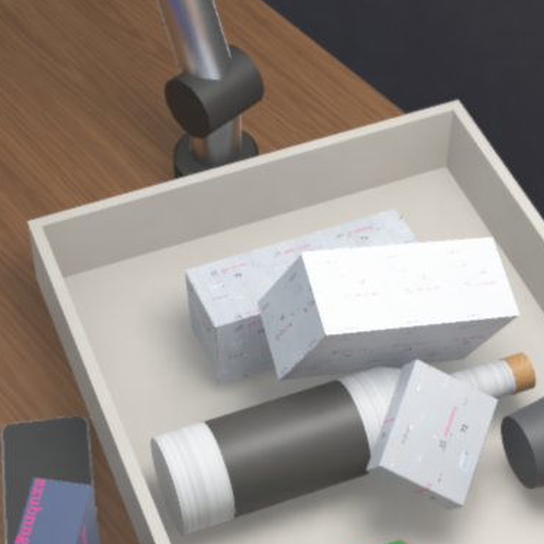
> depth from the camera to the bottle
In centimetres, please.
117.1
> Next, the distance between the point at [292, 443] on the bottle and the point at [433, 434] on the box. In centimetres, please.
10.3
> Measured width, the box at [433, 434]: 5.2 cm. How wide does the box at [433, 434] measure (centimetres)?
5.2
